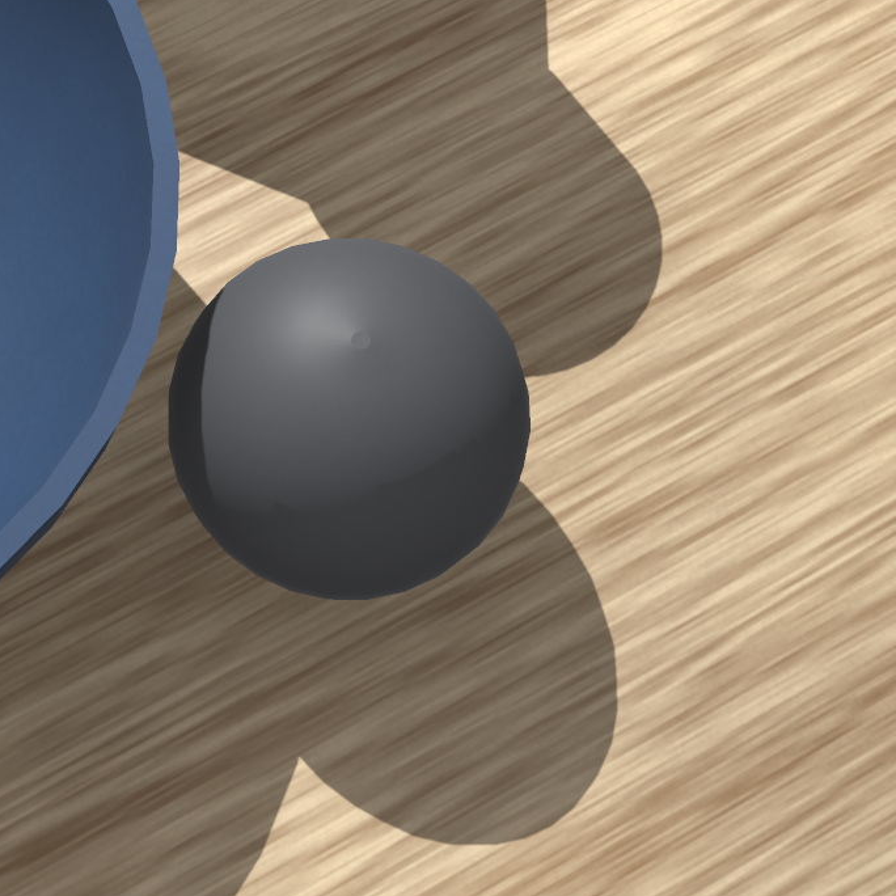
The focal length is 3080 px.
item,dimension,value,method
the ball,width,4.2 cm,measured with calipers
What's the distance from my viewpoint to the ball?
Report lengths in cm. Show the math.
True size ≈ 4.2 cm (as stated)
Endpoints: (168, 419), (529, 419)
Size in pixels = 529 - 168 = 361 px
Distance from the camera = focal length * true size / size in pixels = 3080 * 4.2 / 361 = 35.8 cm
